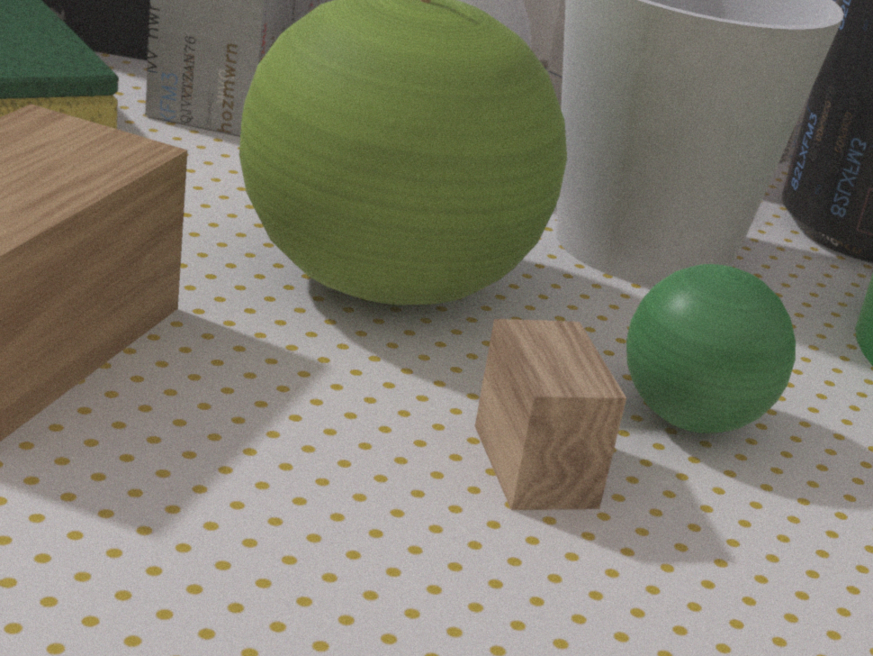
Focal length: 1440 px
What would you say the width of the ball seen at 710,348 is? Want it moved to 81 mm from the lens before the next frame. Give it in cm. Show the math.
Distance ≈ 33.3 cm
Endpoints: (626, 348), (795, 348)
Apparent span = 795 - 626 = 169 px
Real span = distance × apparent span / focal length = 33.3 × 169 / 1440 = 3.9 cm
